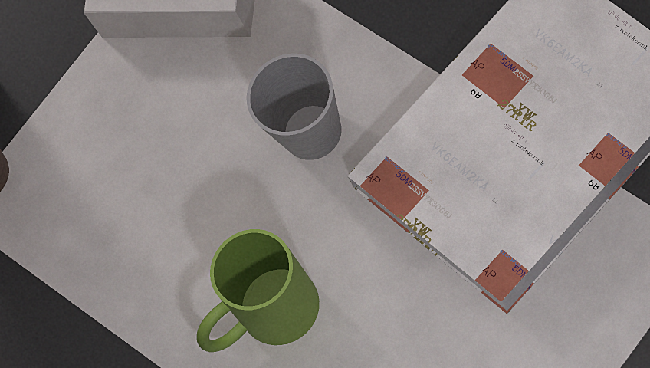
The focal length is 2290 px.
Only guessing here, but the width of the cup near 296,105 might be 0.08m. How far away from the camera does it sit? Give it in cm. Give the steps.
Real span ≈ 6.9 cm
Endpoints: (252, 116), (335, 99)
Apparent span = √((335 - 252)² + (116 - 99)²) = 85 px
Distance from the camera = focal length · real span / apparent span = 2290 · 6.9 / 85 = 185.9 cm
